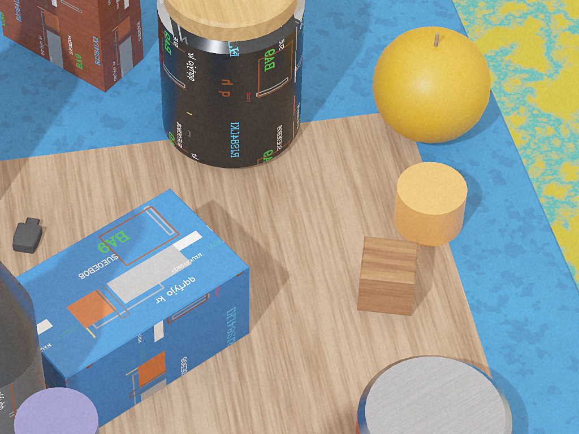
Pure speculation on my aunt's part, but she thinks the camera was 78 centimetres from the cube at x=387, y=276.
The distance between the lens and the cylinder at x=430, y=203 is 108.2 centimetres.
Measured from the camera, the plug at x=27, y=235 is 108.8 centimetres away.
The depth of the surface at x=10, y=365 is 87.7 centimetres.
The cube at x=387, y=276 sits 104.2 centimetres from the camera.
